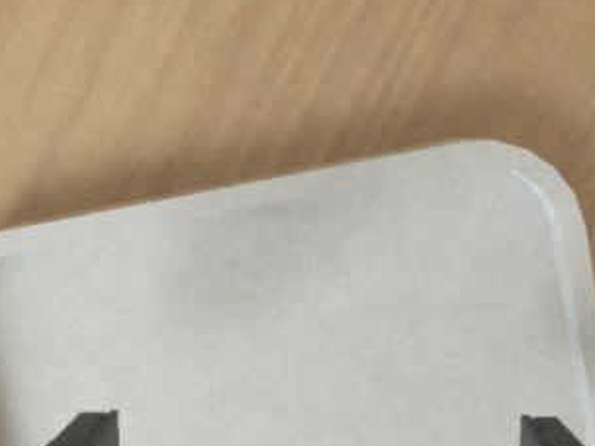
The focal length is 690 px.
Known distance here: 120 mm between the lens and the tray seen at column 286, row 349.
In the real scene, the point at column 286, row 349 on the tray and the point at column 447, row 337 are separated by 27 mm, point to point.
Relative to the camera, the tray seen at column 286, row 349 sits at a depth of 120 mm.
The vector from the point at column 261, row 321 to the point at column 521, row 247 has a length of 46 mm.
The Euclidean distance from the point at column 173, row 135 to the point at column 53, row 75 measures 22 mm.
